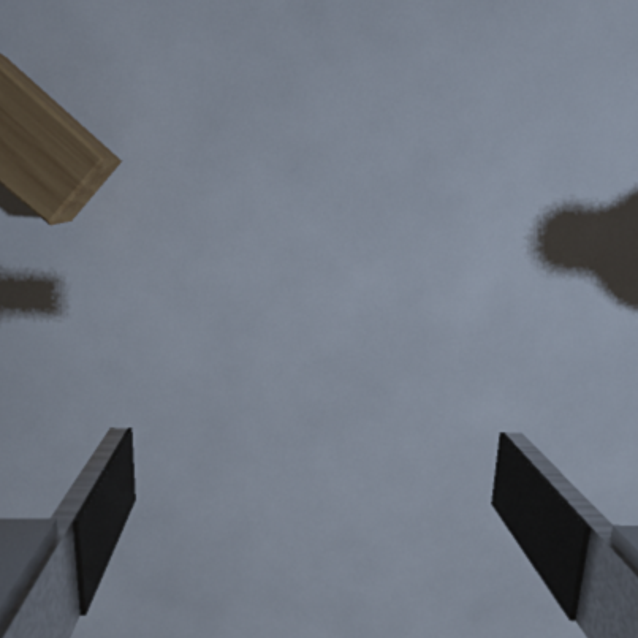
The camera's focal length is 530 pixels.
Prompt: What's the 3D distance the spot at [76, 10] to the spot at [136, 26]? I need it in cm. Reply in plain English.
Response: A string stretched from the spot at [76, 10] to the spot at [136, 26] would measure 2.6 centimetres.

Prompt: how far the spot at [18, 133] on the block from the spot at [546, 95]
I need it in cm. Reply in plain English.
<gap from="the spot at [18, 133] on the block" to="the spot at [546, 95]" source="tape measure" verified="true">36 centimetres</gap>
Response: Measured point to point, the spot at [18, 133] on the block and the spot at [546, 95] are 36 centimetres apart.

